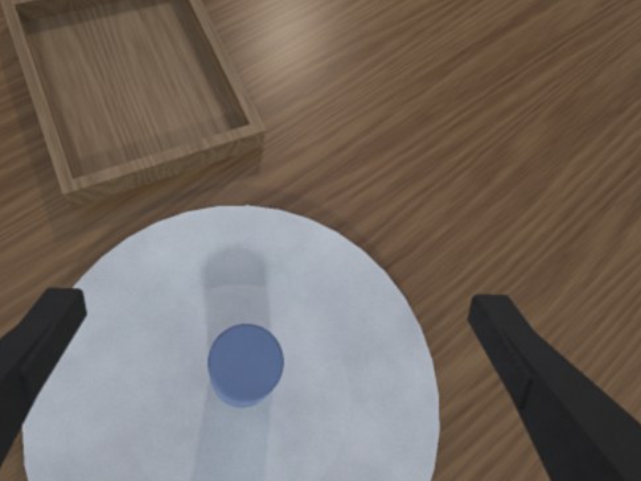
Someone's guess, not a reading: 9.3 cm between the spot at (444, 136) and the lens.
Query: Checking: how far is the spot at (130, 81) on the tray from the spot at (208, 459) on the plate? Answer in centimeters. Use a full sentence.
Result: The segment joining the spot at (130, 81) on the tray and the spot at (208, 459) on the plate has a length of 22.9 cm.
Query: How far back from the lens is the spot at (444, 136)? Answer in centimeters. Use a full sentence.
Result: The depth of the spot at (444, 136) is 33.6 cm.
